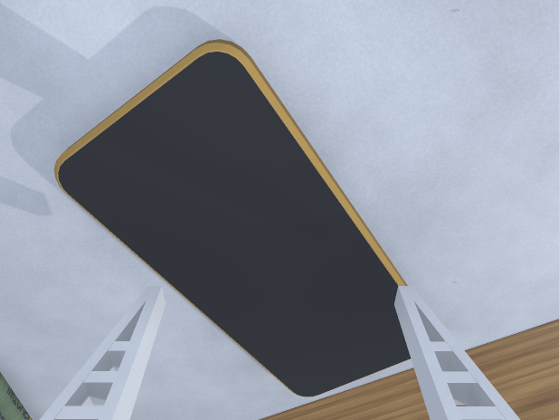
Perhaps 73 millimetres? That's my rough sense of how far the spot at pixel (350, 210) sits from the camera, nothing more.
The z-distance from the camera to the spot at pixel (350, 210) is 137 millimetres.
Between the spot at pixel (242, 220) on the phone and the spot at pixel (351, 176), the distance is 41 millimetres.
